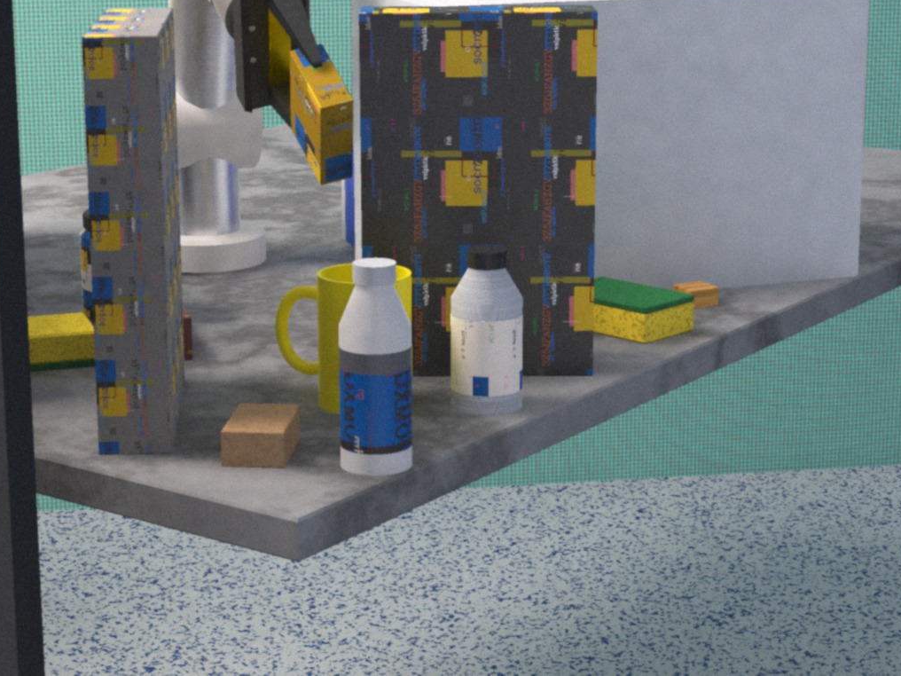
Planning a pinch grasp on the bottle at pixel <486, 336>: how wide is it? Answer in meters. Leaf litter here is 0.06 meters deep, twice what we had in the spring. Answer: 0.05
